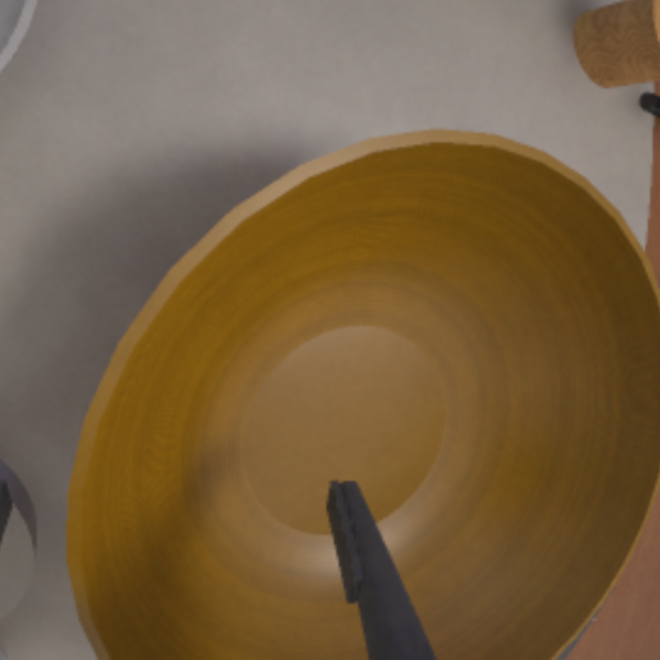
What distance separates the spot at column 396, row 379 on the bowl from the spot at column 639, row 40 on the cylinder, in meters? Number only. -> 0.168
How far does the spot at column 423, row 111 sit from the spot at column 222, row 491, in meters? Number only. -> 0.152
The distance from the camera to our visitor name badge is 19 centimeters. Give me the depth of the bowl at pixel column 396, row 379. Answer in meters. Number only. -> 0.212
